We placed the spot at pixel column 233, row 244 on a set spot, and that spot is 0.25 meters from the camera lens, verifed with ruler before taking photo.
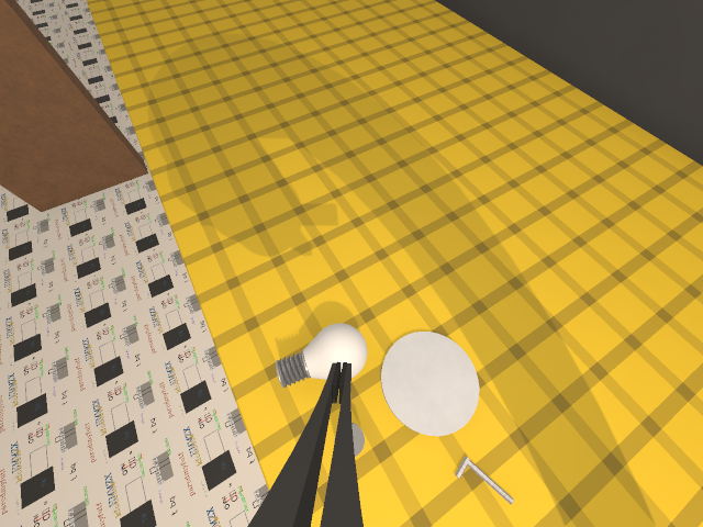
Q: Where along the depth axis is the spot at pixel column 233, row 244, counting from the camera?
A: 0.25 meters
